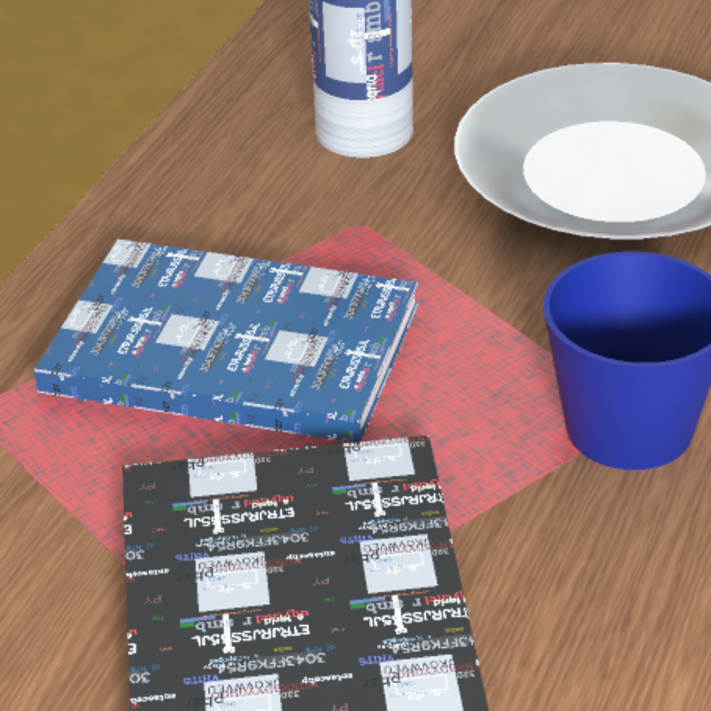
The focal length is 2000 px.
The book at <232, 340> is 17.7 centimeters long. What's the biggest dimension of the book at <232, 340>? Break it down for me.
Physical size = 17.7 cm, as given
There's nothing to calculate: the length is 17.7 cm.
